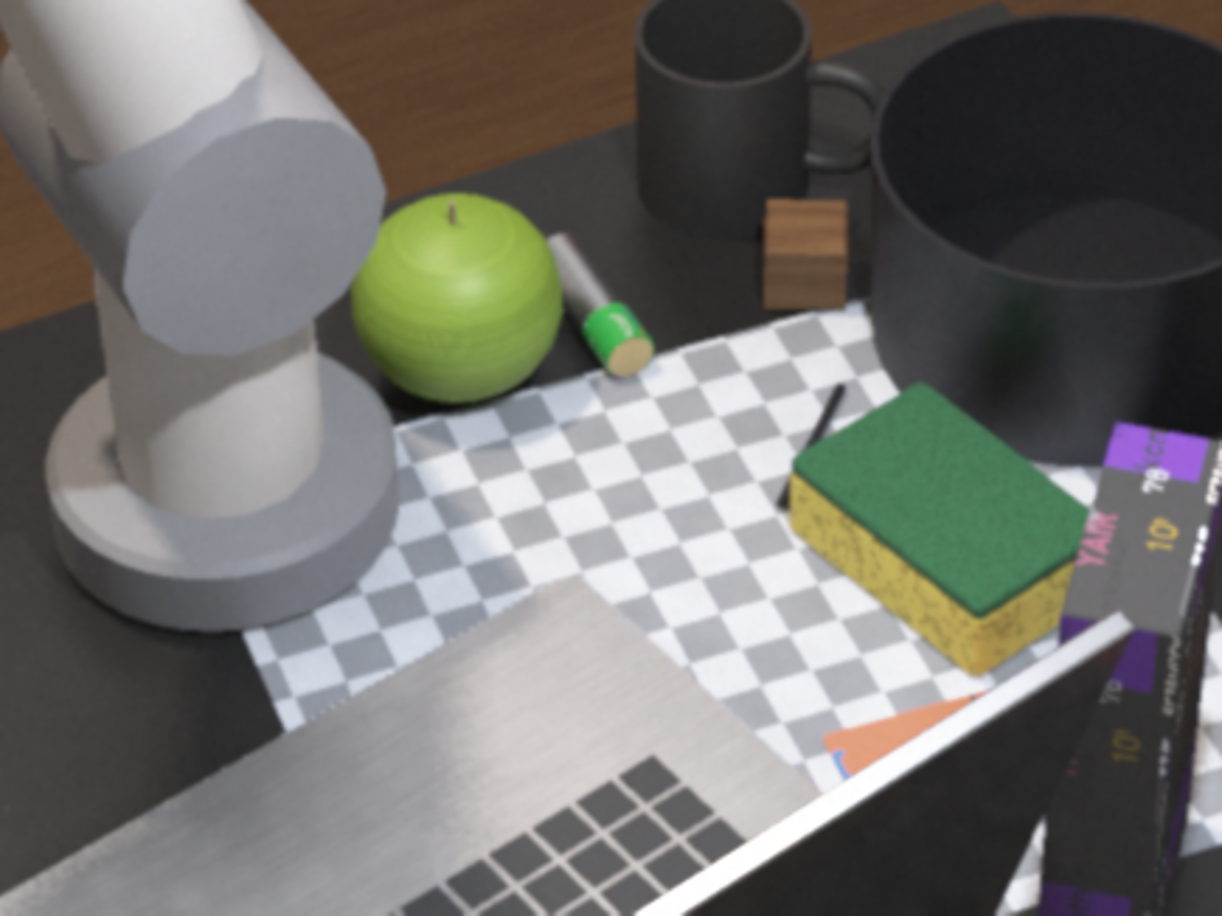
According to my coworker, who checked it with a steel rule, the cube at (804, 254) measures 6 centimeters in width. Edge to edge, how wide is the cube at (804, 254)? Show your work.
True size = 6.0 cm (given)
Answer: 6.0 cm
